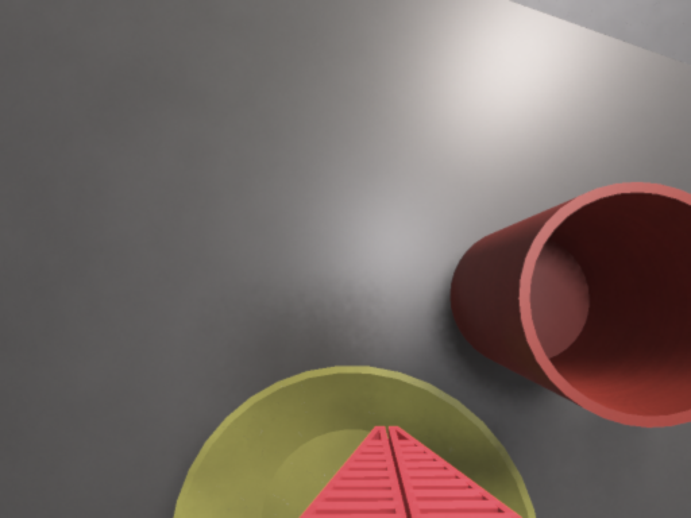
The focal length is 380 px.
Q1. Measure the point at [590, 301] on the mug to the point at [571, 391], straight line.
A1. 9.7cm

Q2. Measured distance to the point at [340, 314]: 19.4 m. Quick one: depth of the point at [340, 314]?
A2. That 19.4 m doesn't fit this picture. I'd estimate 19.4cm.

